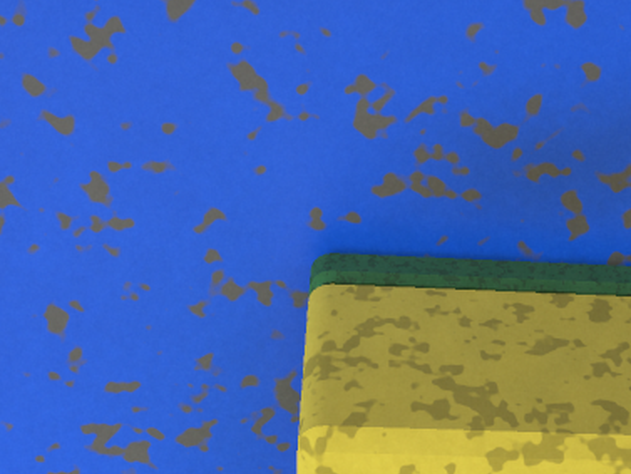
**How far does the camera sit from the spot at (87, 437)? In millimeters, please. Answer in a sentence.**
Relative to the camera, the spot at (87, 437) sits at a depth of 191 mm.

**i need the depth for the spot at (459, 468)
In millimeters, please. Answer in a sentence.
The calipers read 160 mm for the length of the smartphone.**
The spot at (459, 468) sits 143 mm from the camera.

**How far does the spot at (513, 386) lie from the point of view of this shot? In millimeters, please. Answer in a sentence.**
The range from the camera to the spot at (513, 386) is 149 mm.

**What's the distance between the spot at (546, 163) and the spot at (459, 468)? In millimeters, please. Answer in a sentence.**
From the spot at (546, 163) to the spot at (459, 468) it is 42 mm.

